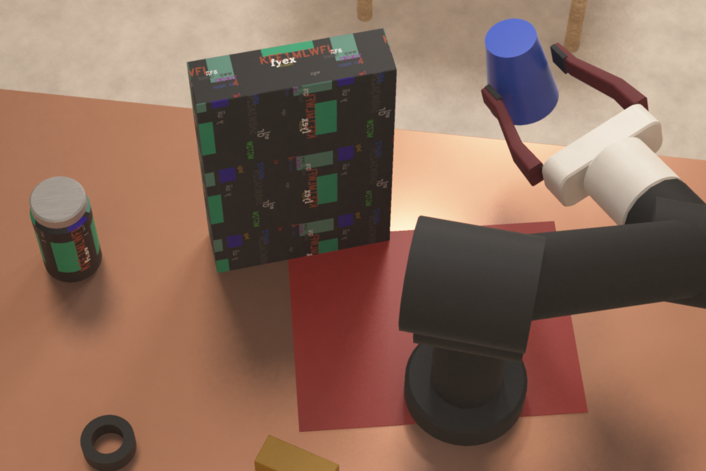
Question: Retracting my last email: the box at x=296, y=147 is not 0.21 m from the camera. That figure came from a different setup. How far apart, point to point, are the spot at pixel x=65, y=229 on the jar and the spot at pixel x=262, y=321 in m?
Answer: 0.23

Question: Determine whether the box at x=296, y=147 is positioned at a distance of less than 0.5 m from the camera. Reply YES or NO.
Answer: NO

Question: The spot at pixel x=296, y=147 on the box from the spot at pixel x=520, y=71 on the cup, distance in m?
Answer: 0.24

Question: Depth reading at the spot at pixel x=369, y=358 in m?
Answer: 1.66

